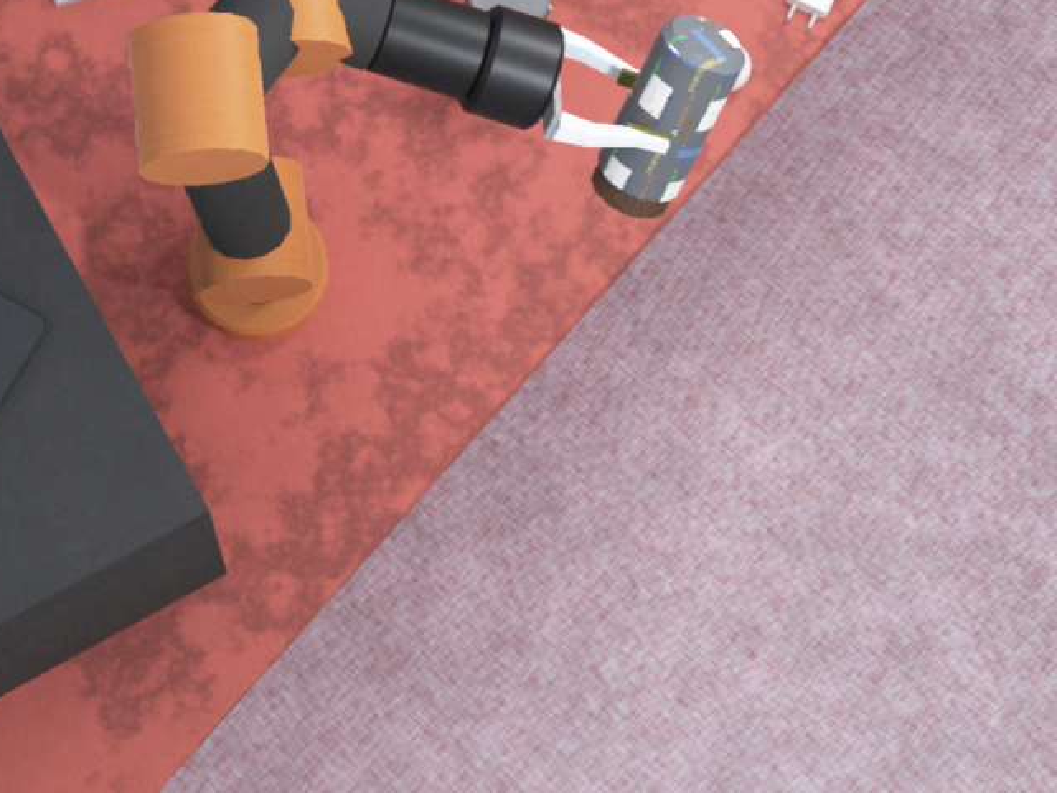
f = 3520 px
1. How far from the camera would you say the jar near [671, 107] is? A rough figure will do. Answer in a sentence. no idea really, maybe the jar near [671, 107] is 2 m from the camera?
It's 2.5 m away.
